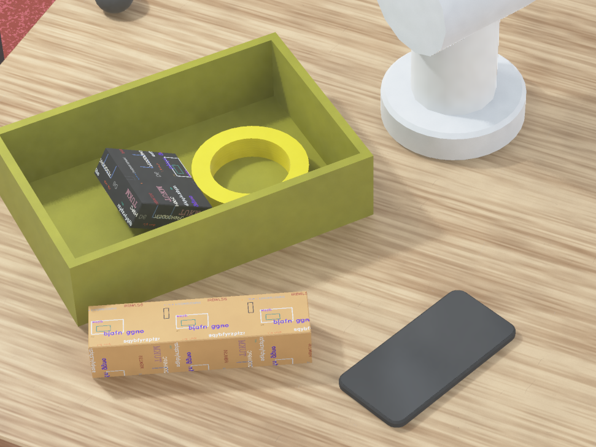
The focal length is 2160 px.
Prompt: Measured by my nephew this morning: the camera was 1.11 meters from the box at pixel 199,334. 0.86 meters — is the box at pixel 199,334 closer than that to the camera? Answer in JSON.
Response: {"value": false}

